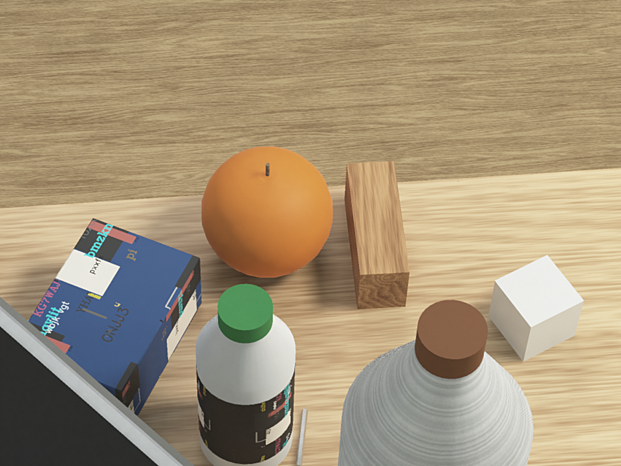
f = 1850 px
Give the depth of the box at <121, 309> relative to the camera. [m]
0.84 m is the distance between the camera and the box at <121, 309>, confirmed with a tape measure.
0.84 m

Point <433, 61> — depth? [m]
1.84 m

